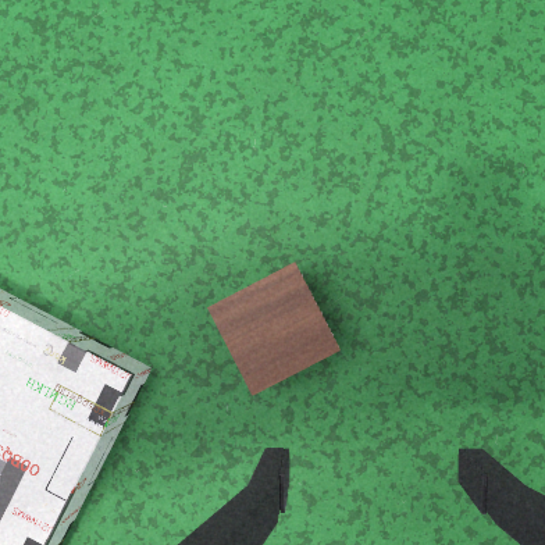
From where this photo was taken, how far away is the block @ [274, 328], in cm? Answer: 19.5 cm
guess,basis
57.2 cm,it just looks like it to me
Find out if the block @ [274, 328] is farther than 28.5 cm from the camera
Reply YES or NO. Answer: NO
